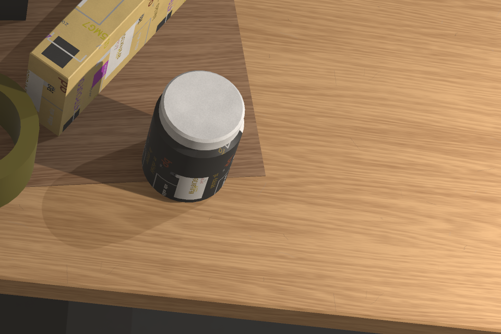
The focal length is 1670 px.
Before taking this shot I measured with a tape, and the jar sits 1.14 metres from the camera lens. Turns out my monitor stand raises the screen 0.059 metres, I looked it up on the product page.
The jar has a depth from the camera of 1.14 metres.
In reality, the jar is 0.06 metres wide.
